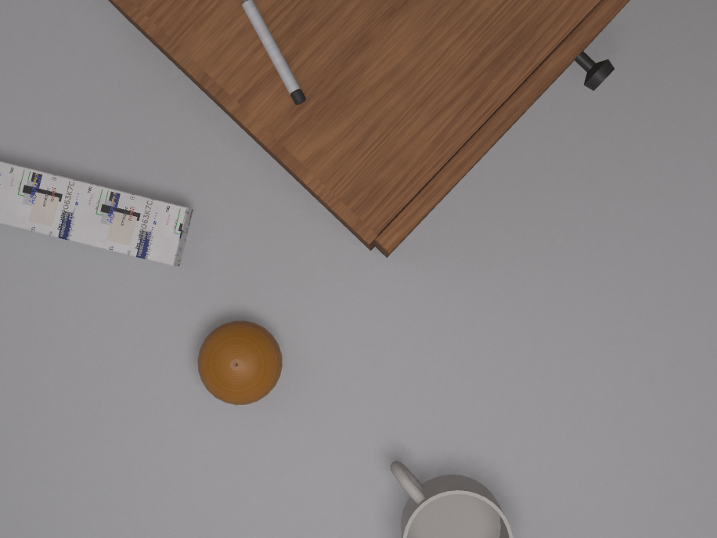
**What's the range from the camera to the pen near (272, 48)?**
1006 mm

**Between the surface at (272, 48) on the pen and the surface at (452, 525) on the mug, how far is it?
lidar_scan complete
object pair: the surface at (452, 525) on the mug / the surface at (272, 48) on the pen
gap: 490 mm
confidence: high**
490 mm

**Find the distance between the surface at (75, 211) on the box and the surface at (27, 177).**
50 mm

